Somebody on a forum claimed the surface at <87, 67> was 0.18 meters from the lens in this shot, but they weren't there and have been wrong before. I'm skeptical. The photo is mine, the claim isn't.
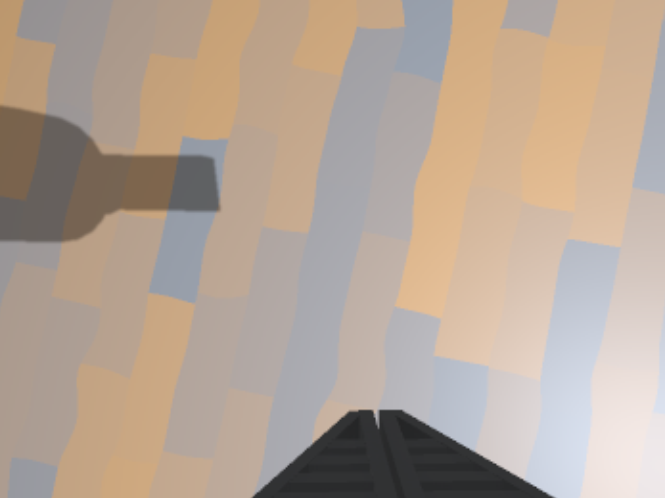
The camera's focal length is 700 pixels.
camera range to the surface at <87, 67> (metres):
0.248
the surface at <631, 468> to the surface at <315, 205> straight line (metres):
0.135
